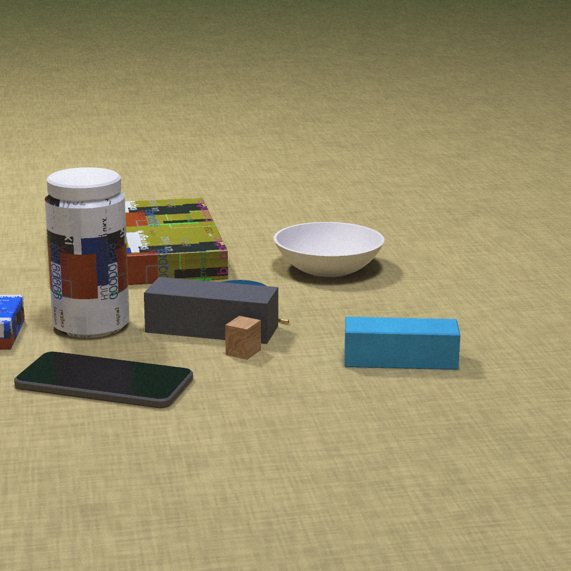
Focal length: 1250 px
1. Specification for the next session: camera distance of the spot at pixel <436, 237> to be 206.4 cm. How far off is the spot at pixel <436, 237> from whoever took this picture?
146.6 cm.
